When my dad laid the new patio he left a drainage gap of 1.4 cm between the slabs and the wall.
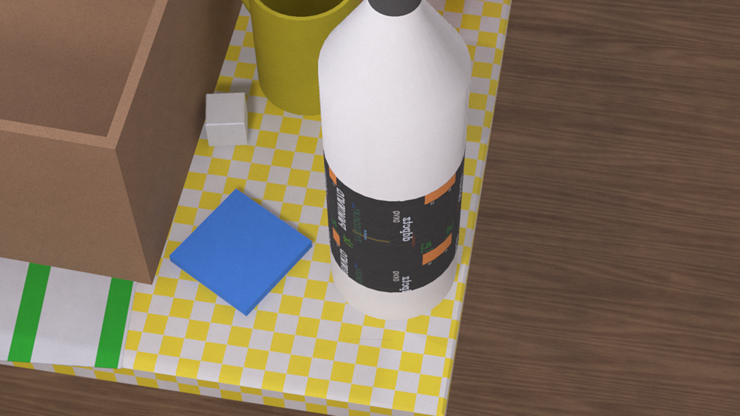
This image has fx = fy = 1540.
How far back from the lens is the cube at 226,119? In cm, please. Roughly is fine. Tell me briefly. About 112 cm from the camera.
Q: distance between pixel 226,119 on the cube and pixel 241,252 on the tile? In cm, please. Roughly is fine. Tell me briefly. About 10 cm.
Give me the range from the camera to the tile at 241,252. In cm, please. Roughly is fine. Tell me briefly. It's about 108 cm away.
